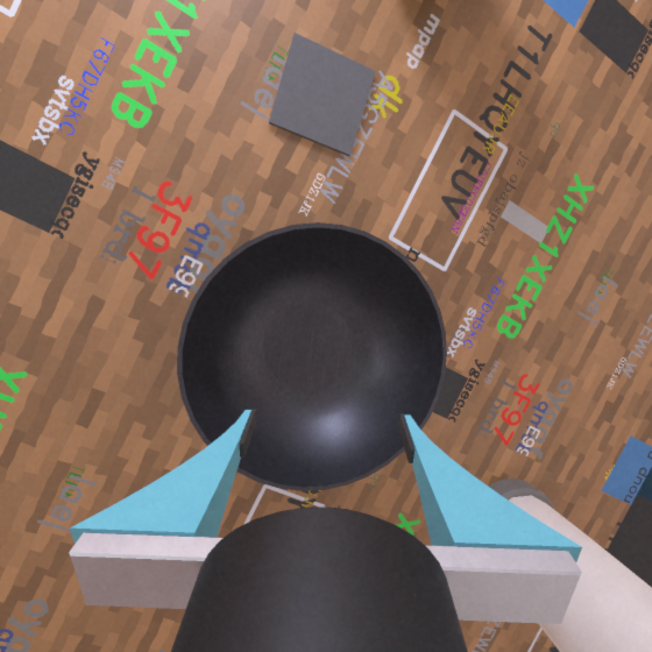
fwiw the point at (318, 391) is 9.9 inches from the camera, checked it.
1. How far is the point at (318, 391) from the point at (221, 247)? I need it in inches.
About 4.6 inches
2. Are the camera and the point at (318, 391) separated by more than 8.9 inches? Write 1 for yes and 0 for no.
1
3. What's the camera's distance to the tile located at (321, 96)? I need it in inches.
About 8.9 inches
